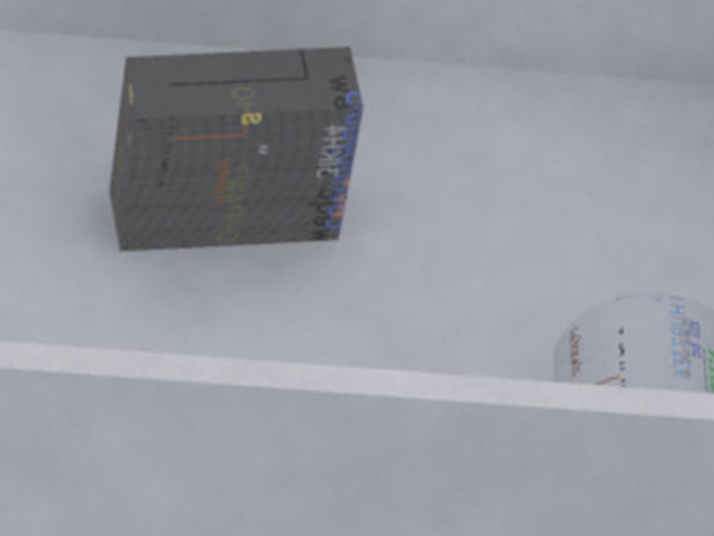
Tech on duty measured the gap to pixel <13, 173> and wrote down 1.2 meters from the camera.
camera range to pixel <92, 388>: 1 meter
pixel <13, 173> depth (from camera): 1.2 meters
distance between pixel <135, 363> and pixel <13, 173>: 0.2 meters
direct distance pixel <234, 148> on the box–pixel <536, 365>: 0.1 meters
